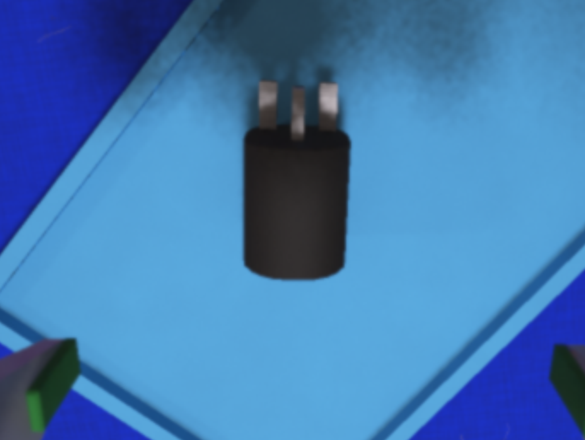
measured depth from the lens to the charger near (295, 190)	20 centimeters
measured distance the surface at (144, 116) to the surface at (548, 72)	16 centimeters
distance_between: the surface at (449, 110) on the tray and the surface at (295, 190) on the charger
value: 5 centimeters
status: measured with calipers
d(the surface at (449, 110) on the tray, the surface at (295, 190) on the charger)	5 centimeters
